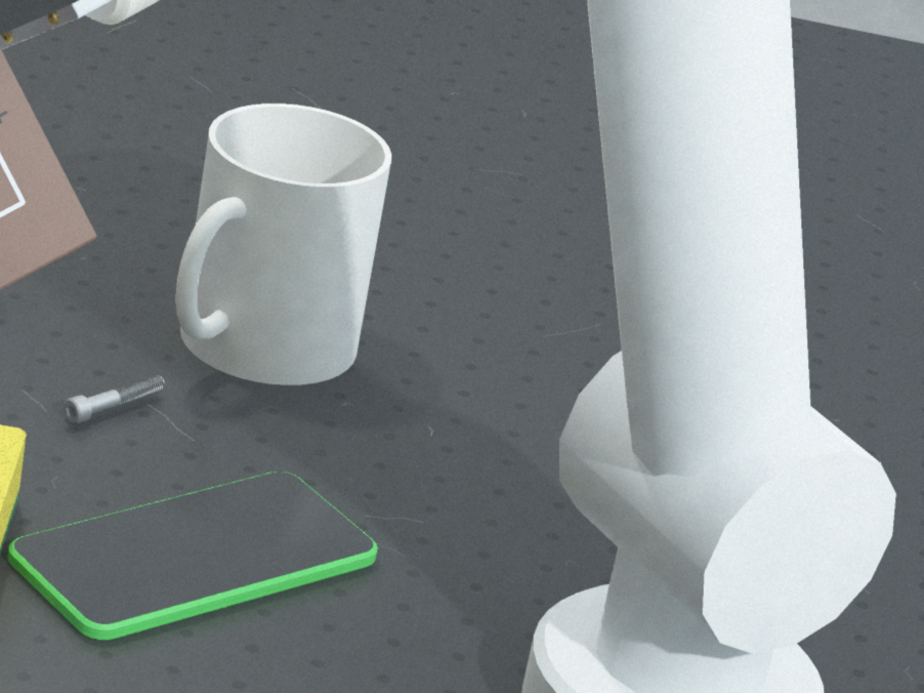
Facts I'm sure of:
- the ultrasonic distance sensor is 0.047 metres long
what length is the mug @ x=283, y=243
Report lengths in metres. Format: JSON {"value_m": 0.14}
